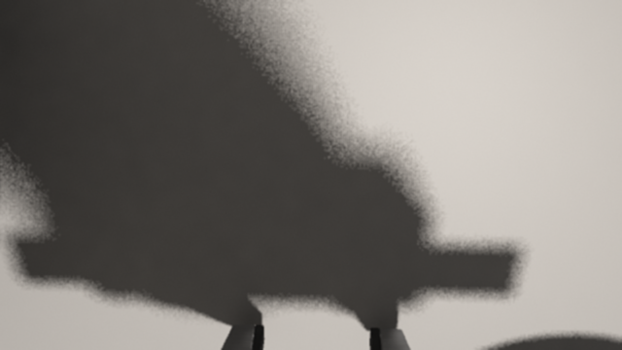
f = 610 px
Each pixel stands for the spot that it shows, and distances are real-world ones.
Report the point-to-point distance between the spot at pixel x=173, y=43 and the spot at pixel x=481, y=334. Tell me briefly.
I get 3.9 inches.
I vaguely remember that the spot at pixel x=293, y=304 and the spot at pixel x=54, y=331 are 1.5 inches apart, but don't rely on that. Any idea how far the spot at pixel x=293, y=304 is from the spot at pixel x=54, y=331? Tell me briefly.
About 2.4 inches, straight-line.
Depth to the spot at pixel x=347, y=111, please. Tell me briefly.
Its depth is about 4.6 inches.
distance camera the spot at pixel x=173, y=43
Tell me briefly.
Approximately 4.4 inches.
